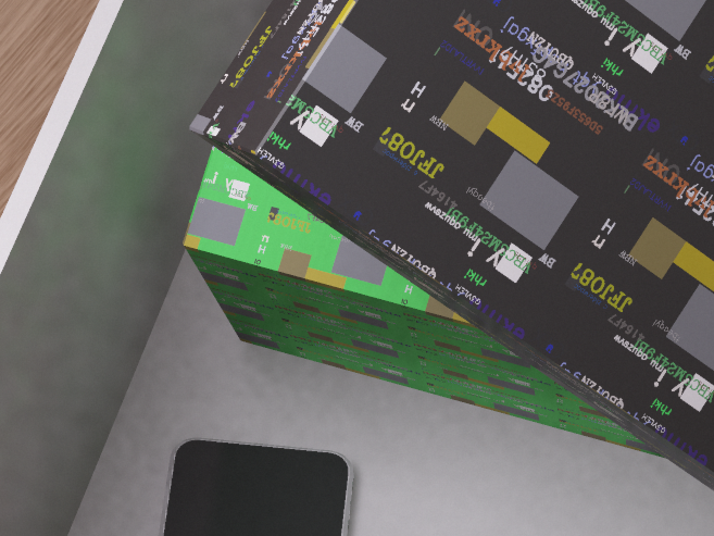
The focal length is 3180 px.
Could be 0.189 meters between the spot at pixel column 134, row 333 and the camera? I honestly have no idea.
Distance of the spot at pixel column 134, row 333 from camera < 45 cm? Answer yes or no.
No
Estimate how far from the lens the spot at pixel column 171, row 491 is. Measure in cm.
117.9 cm
